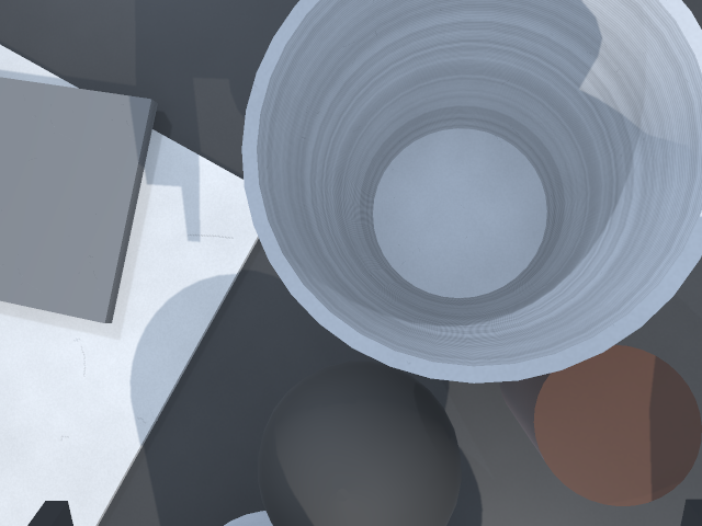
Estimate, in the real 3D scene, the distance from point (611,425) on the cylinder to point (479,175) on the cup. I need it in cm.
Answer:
9.6
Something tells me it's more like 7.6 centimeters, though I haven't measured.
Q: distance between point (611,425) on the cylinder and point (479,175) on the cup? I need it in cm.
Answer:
9.6
